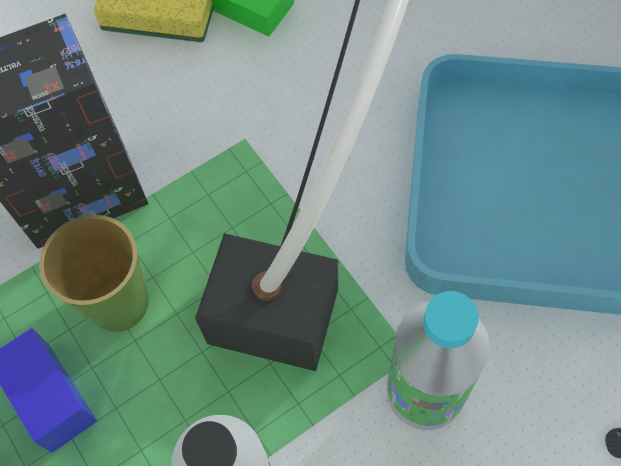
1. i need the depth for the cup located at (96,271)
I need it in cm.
65.2cm
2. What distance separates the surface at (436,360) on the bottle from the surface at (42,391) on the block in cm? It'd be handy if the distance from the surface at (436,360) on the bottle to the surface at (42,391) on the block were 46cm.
28.2cm
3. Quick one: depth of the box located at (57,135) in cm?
57.4cm
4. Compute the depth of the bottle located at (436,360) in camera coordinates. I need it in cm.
49.5cm
